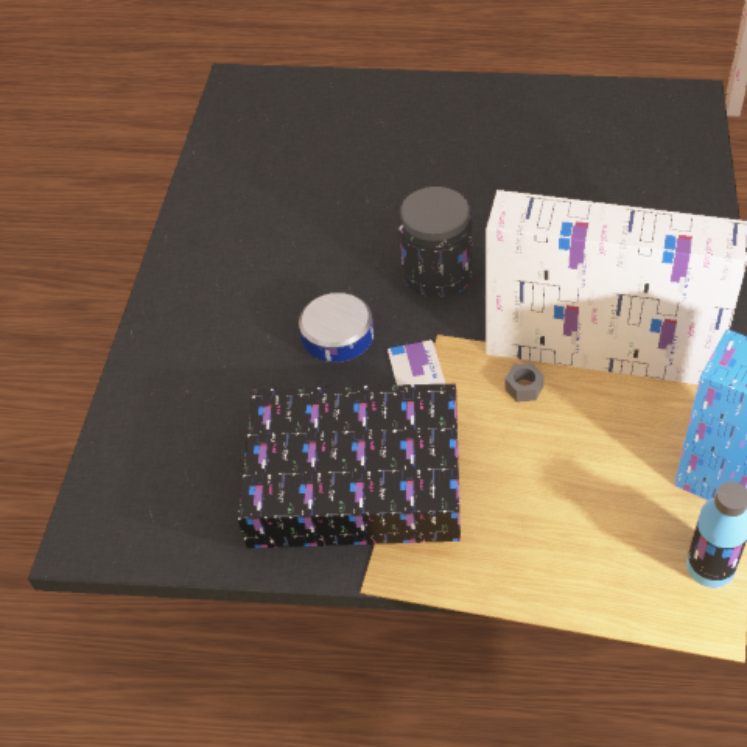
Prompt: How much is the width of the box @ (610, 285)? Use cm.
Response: Around 26.1 centimeters

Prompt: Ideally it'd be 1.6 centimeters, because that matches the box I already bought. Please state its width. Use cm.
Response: Around 26.1 centimeters

